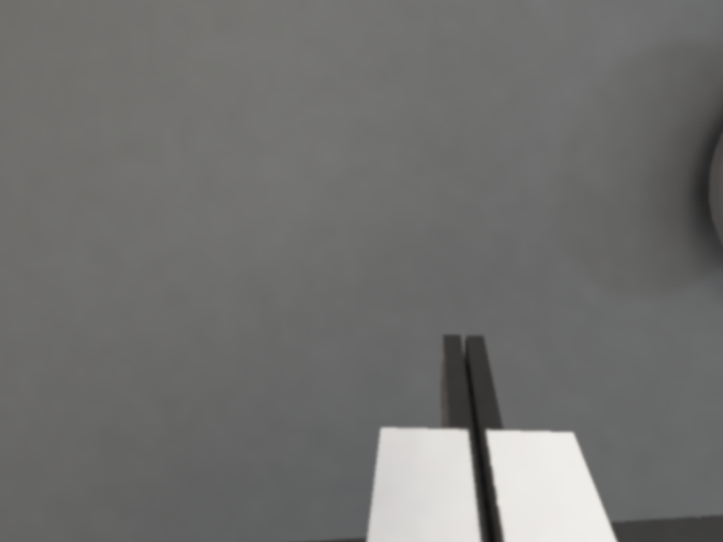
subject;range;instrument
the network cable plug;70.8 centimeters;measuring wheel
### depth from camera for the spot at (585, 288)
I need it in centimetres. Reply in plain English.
The distance from the camera to the spot at (585, 288) is 28.7 centimeters.

